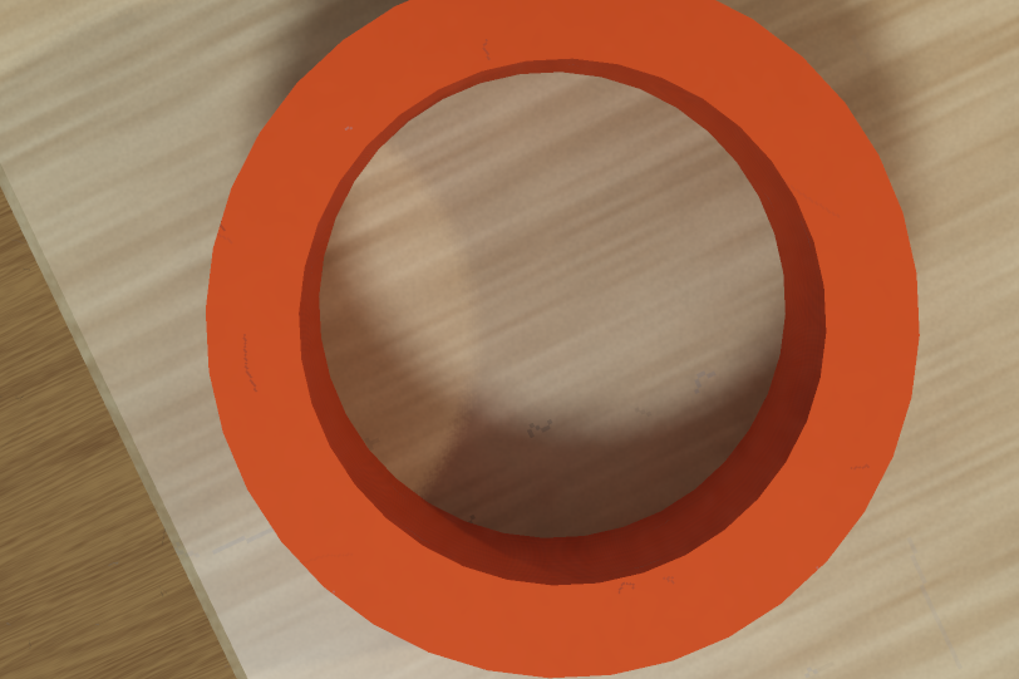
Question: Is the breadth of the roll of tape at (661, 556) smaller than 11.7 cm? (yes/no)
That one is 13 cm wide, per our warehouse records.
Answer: No

